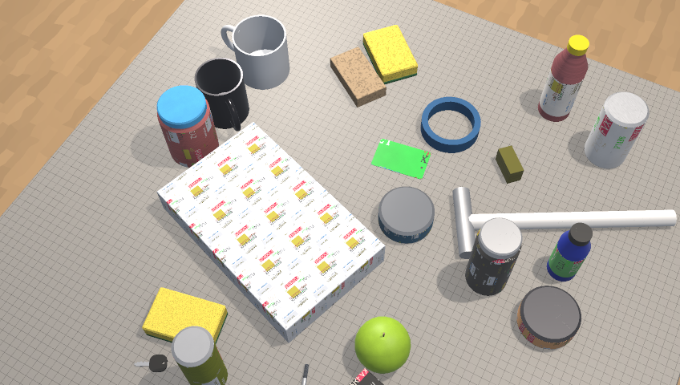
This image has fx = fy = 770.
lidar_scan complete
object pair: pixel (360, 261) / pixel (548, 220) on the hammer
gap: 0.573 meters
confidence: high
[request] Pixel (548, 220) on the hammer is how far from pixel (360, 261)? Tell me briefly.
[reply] 0.573 meters, as you mentioned.
